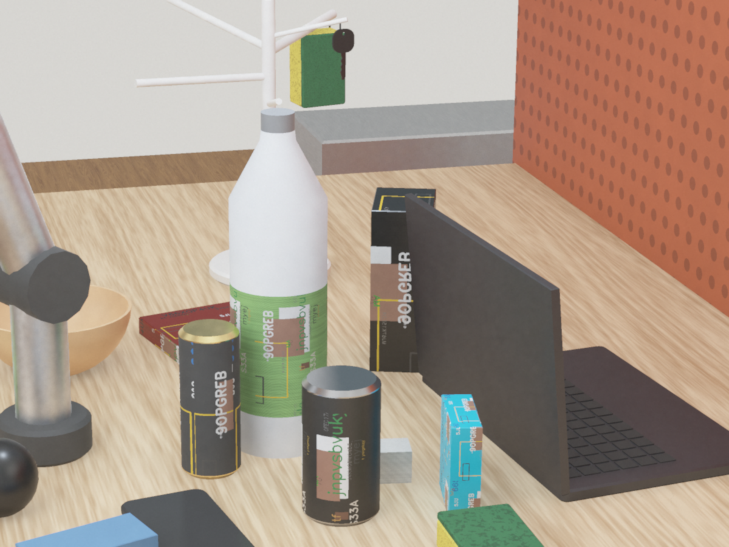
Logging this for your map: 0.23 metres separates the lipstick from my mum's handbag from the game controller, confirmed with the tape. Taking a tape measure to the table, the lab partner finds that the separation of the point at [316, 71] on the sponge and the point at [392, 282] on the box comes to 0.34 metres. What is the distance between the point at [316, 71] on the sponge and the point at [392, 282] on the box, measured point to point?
0.34 metres
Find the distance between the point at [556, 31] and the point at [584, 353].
about 0.56 metres
